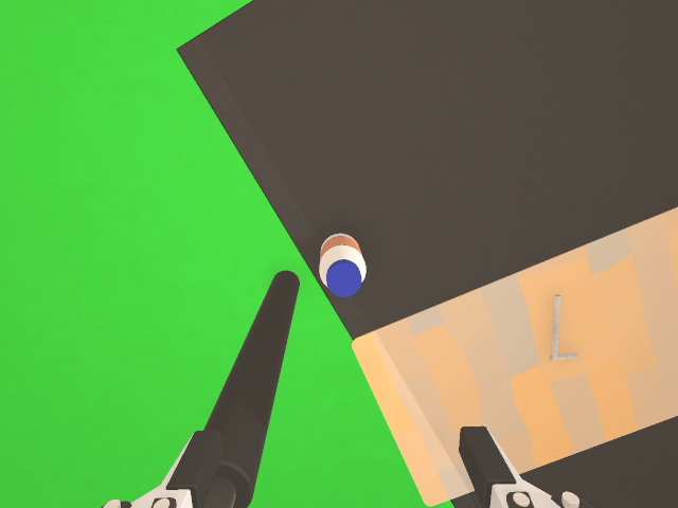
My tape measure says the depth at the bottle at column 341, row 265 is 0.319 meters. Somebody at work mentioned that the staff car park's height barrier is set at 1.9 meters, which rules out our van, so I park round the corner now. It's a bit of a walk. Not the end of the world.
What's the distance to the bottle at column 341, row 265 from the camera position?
0.319 meters
